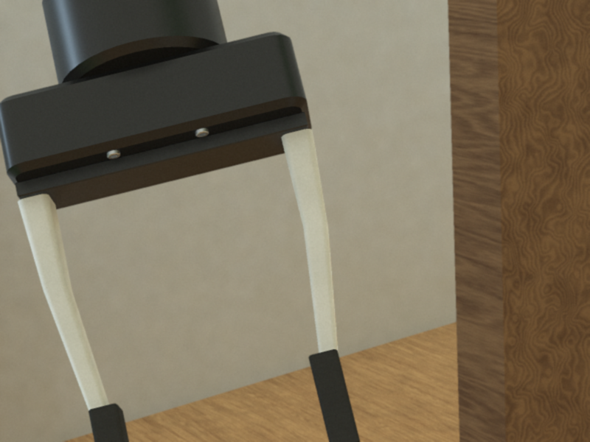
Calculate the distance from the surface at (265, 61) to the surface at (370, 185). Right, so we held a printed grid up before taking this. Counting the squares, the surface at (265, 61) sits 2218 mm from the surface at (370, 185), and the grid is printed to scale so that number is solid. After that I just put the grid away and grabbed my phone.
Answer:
2218 mm
